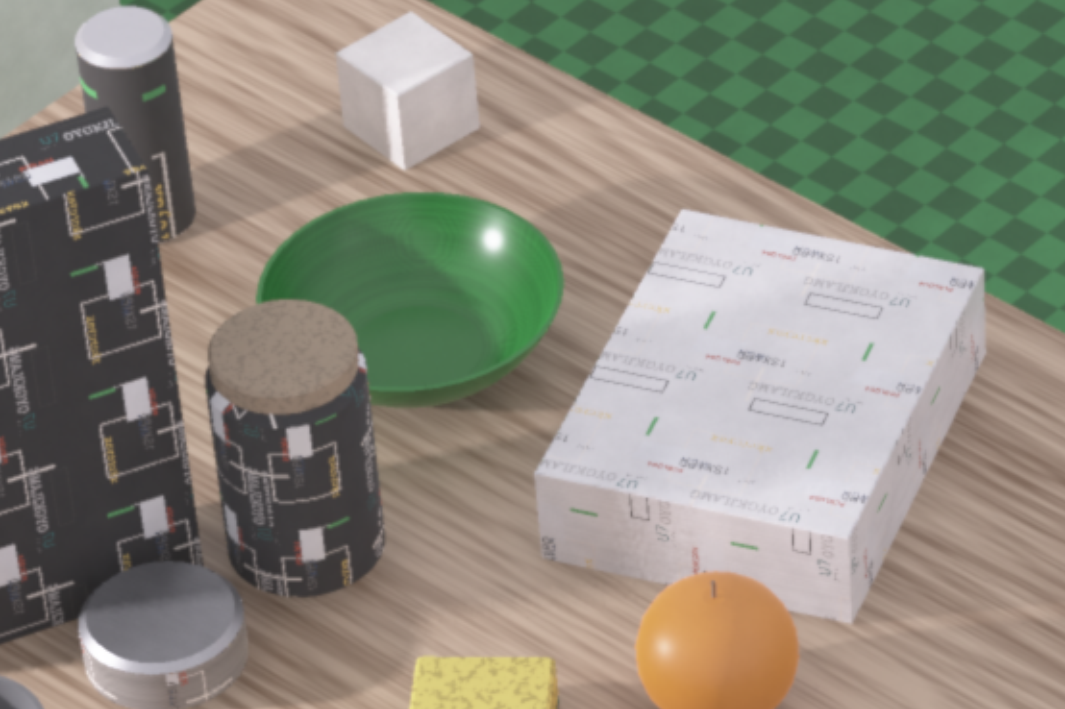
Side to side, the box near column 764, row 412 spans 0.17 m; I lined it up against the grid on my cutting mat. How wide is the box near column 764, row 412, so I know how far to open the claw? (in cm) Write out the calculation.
True size = 17.0 cm (your figure)
Answer: 17.0 cm
